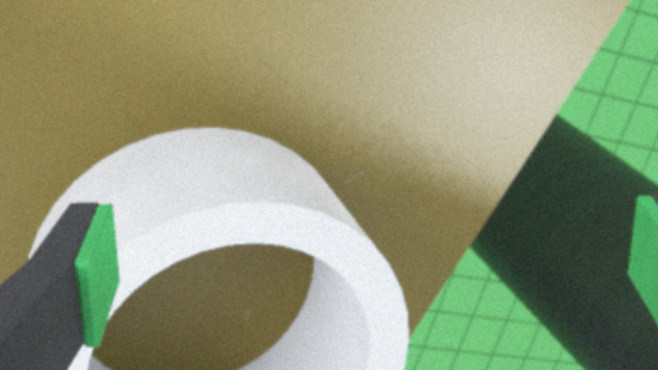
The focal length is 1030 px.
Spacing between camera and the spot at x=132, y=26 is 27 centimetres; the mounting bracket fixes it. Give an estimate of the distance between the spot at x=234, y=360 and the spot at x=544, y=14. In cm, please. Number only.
14.4

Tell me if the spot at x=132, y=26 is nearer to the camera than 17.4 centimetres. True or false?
false

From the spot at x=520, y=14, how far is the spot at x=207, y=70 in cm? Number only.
9.6

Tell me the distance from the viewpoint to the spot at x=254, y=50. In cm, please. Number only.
28.4

